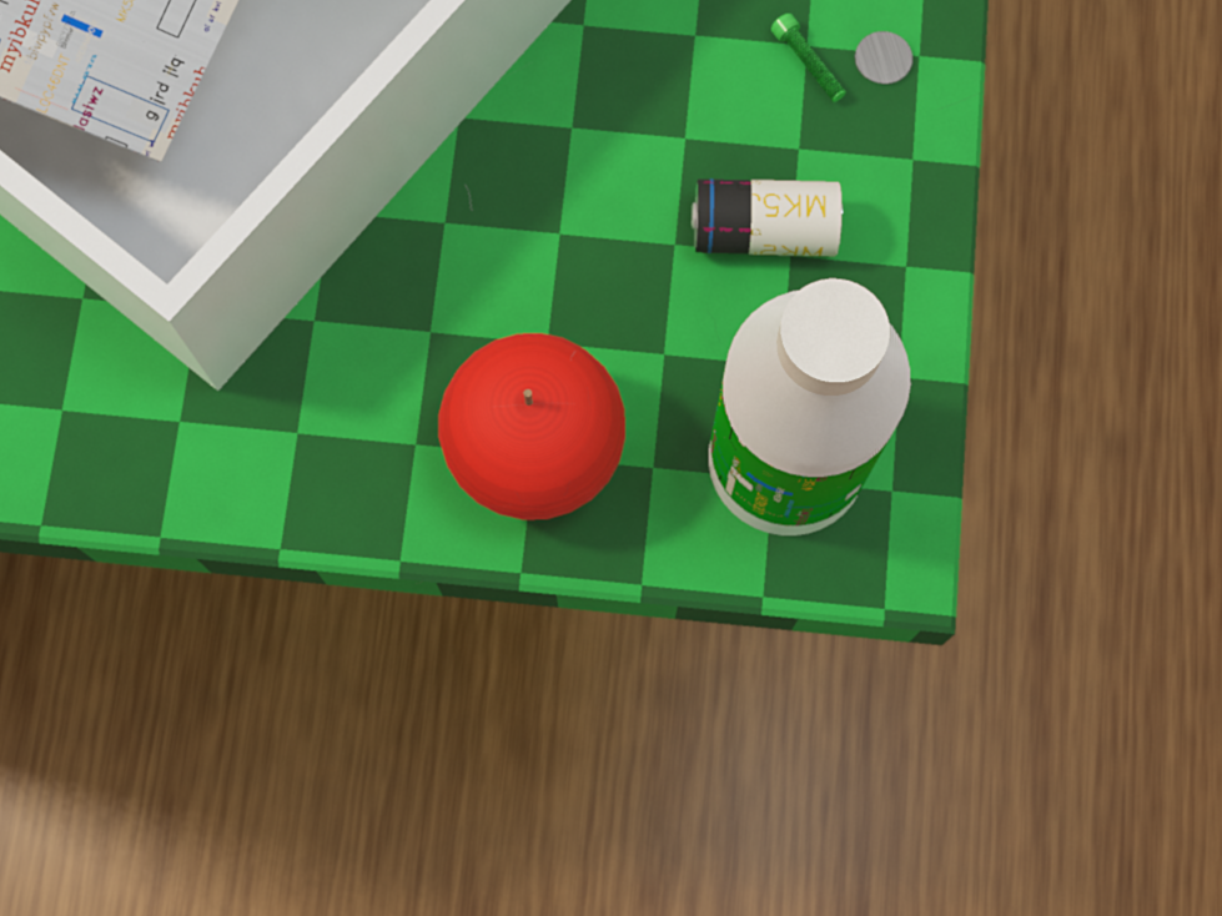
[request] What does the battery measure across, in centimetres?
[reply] approx. 2.5 cm
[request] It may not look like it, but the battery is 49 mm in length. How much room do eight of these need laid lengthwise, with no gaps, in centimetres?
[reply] 39.2 cm
